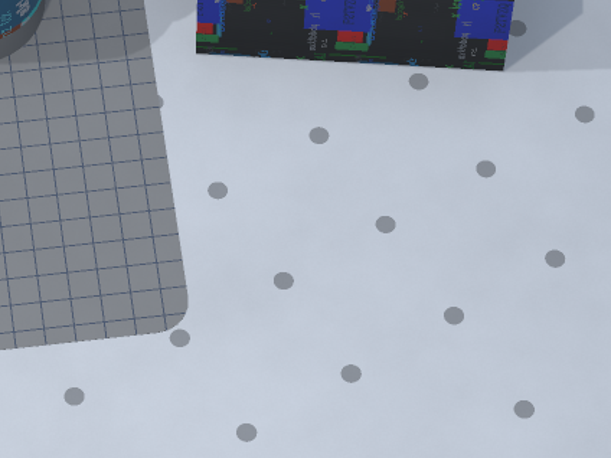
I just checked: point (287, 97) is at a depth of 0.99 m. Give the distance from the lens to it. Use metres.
0.99 m
